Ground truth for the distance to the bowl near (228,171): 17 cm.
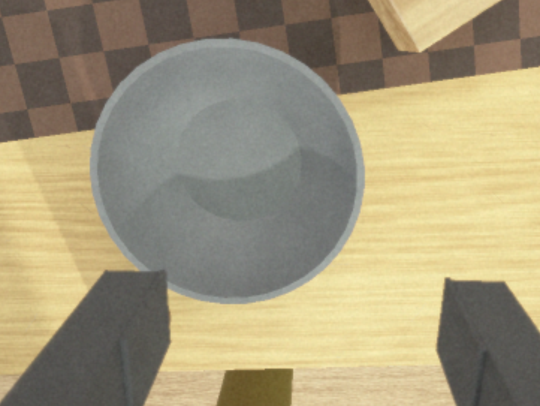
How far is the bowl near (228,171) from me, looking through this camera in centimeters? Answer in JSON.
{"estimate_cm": 17}
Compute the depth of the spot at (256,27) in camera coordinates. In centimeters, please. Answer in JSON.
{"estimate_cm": 16}
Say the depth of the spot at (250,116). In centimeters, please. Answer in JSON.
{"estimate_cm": 16}
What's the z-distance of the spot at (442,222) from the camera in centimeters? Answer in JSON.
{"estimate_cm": 17}
